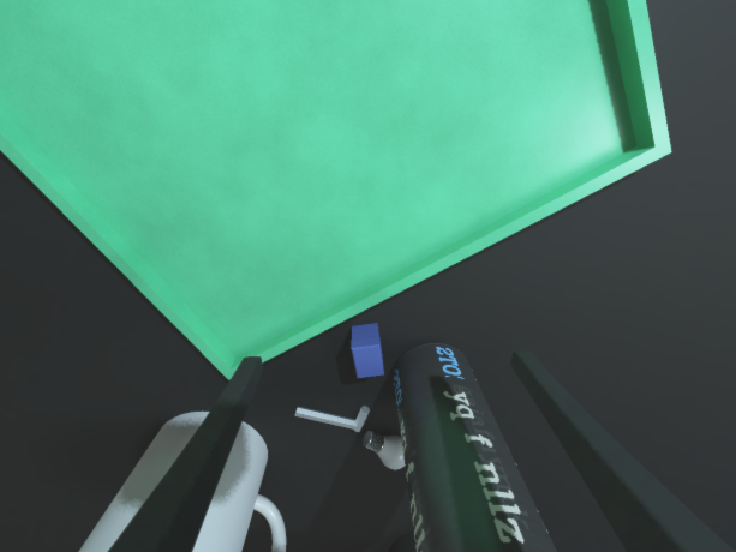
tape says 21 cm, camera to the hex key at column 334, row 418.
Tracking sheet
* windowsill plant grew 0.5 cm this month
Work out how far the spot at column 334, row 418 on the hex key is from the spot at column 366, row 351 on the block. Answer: I get 7.3 cm.
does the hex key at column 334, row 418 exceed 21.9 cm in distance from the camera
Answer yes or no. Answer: no
